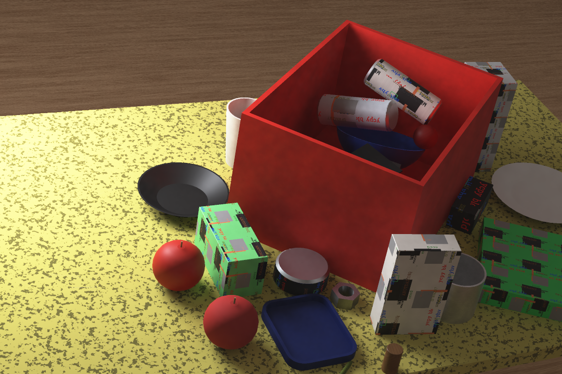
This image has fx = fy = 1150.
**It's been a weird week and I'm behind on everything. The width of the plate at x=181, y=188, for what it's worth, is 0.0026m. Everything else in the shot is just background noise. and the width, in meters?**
That 0.0026m doesn't fit this picture. I'd estimate 0.15m.

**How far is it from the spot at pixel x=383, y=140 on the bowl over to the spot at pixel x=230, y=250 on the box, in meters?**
0.48m

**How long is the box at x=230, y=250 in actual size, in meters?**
0.16m

